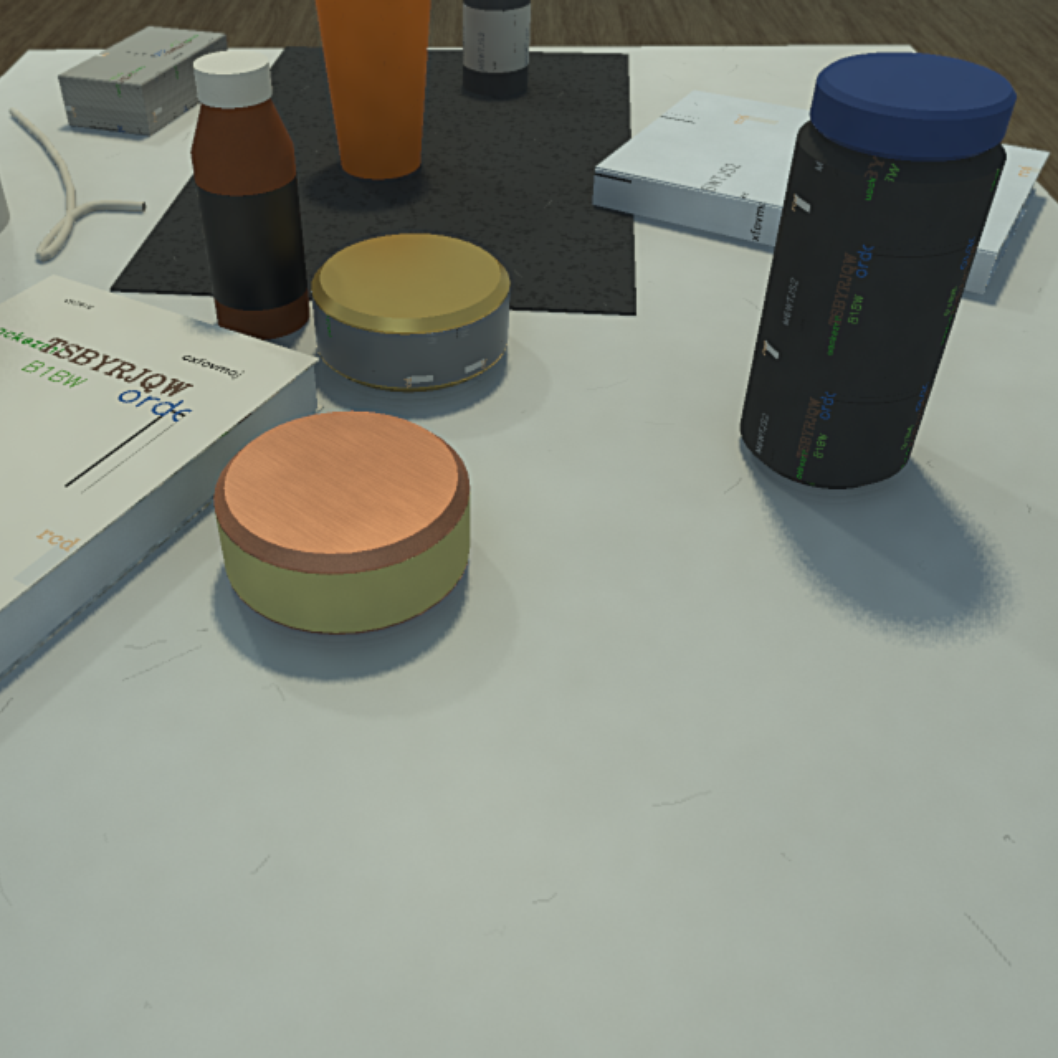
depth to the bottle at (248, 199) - 45.6 centimetres
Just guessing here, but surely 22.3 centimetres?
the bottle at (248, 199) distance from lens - 45.6 centimetres
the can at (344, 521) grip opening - 8 centimetres
